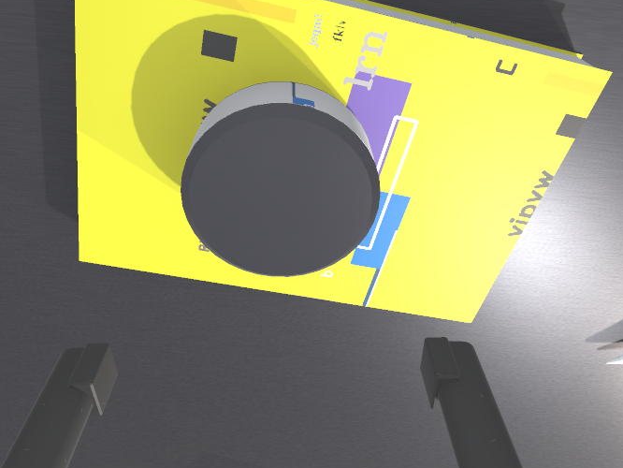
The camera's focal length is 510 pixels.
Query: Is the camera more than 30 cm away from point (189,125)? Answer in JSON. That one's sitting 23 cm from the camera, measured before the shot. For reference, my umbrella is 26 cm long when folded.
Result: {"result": false}
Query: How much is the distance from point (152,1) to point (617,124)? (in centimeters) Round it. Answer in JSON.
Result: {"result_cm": 23}
